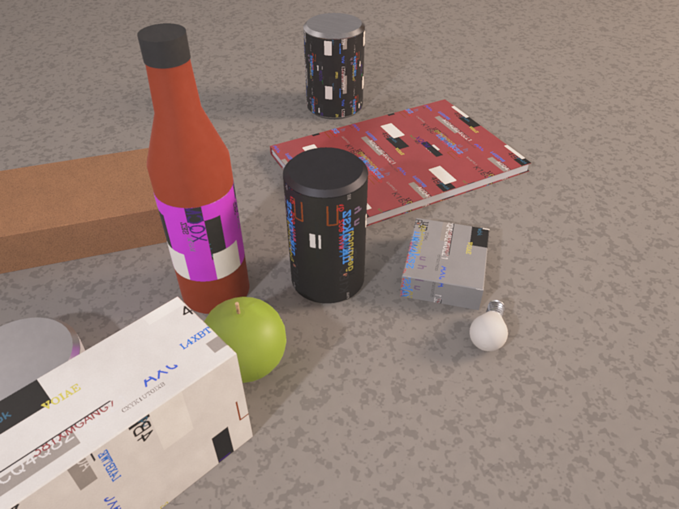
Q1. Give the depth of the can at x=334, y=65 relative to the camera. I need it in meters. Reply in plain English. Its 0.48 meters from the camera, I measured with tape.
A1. The camera is 0.48 meters from the can at x=334, y=65.

